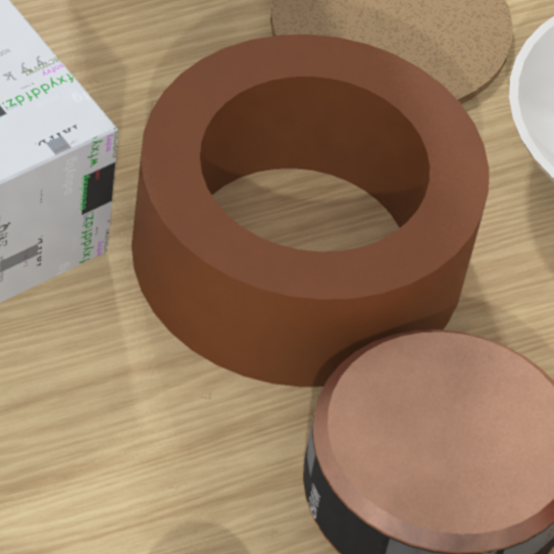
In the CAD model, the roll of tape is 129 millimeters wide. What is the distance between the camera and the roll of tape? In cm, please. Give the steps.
Physical size ≈ 12.9 cm, as given
Opposite edges: (137, 191), (478, 229)
Size in pixels = √((478 − 137)² + (229 − 191)²) = 343 px
Focal length ≈ 2580 px
Distance = focal length × physical size ÷ size in pixels = 2580 × 12.9 ÷ 343 = 97.0 cm
